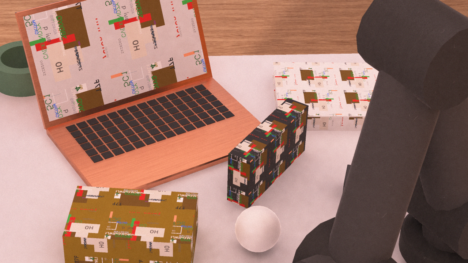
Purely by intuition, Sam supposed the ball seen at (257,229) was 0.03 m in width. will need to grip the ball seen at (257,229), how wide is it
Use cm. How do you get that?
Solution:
Distance ≈ 143.8 cm
Edge pixels: (235, 229), (280, 229)
Apparent size = 280 − 235 = 45 px
Focal length ≈ 1010 px
Physical size = distance × apparent size ÷ focal length = 143.8 × 45 ÷ 1010 = 6.4 cm
